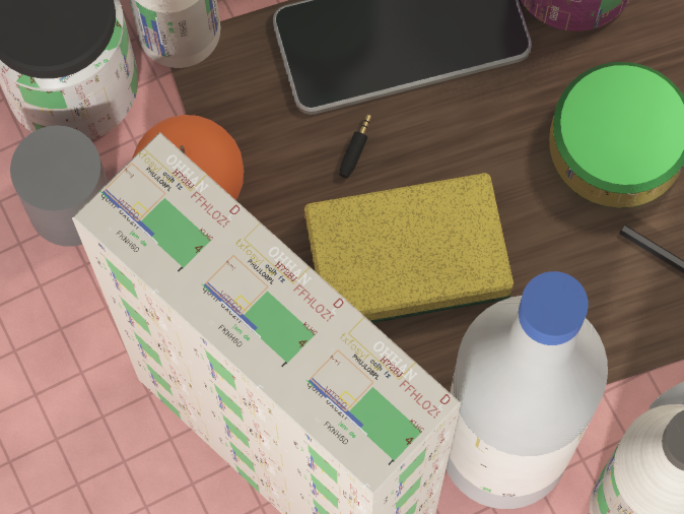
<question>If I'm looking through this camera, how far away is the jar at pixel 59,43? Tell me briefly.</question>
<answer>The jar at pixel 59,43 is at a depth of 45 inches.</answer>
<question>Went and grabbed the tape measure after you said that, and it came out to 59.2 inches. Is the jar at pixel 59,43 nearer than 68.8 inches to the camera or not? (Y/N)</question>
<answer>Y</answer>
